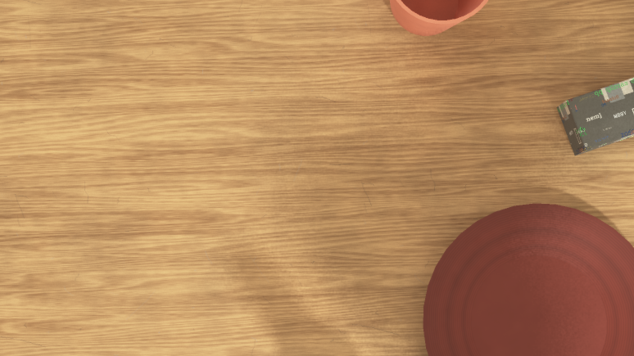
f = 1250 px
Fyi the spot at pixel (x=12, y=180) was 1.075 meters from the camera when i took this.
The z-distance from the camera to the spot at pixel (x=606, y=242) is 1.077 meters.
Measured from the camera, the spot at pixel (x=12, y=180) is 1.075 meters away.
